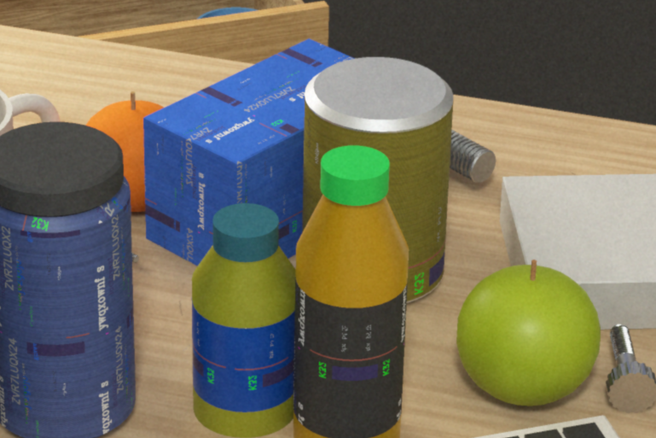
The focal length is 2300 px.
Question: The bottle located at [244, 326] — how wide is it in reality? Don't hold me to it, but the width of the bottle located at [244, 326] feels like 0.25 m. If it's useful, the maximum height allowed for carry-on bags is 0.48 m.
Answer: approx. 0.047 m

